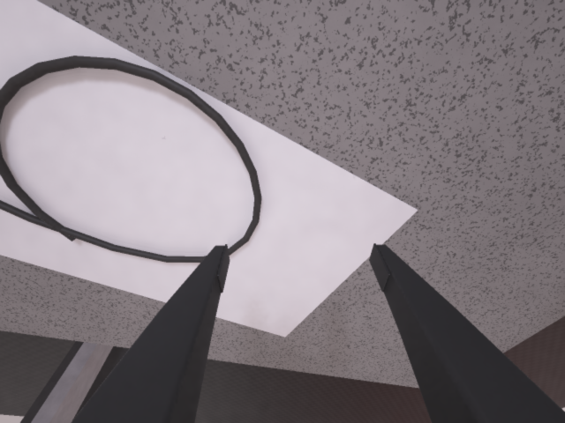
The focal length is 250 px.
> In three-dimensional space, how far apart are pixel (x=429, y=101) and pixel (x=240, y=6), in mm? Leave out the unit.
125
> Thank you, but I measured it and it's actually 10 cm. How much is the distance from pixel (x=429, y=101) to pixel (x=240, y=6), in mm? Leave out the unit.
100
